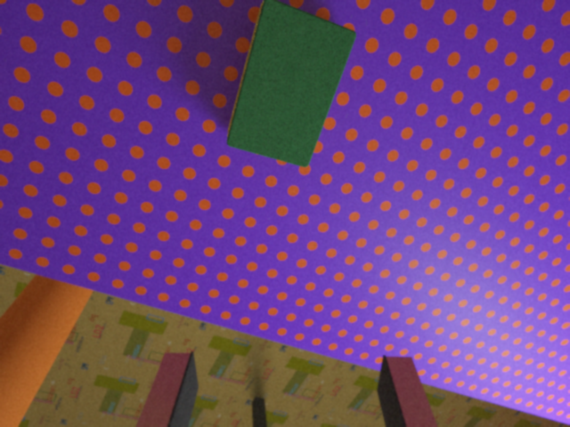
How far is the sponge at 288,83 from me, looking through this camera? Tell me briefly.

Estimated at 21.7 cm.

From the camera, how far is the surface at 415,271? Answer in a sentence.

It's roughly 33.4 cm from the lens.

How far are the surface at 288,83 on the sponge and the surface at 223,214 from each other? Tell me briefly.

11.6 cm or so.

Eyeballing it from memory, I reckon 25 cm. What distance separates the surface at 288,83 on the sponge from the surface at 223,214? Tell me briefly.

About 11.6 cm apart.

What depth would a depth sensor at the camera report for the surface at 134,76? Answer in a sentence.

It's roughly 23.4 cm from the lens.

